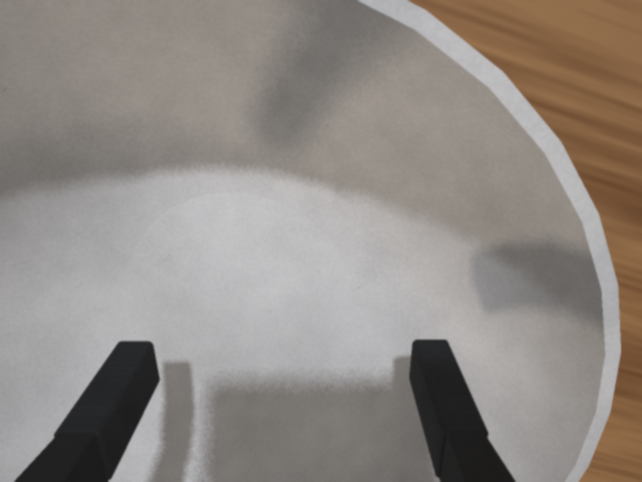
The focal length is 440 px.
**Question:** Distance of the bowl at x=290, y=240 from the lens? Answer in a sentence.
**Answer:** I'd say 13.1 centimetres.

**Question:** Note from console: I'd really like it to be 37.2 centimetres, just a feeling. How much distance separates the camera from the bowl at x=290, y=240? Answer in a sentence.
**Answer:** The depth is 13.1 centimetres.

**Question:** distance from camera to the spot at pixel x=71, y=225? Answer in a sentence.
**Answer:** The camera is 12.6 centimetres from the spot at pixel x=71, y=225.

